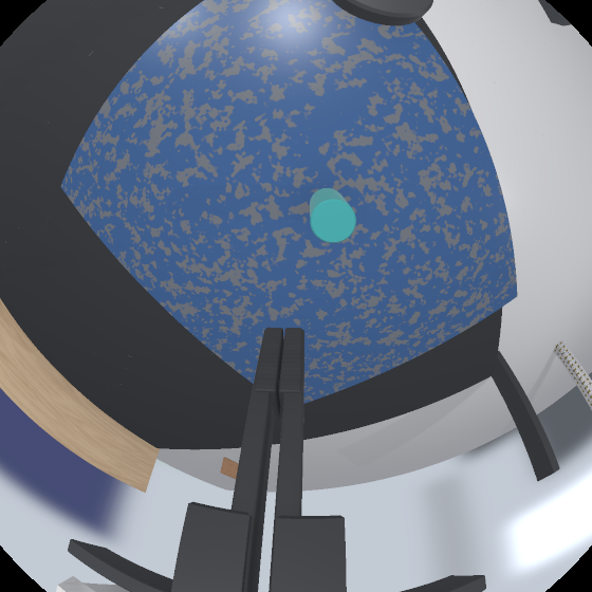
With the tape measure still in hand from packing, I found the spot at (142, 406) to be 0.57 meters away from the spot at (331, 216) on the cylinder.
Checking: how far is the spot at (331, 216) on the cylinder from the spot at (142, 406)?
0.57 meters
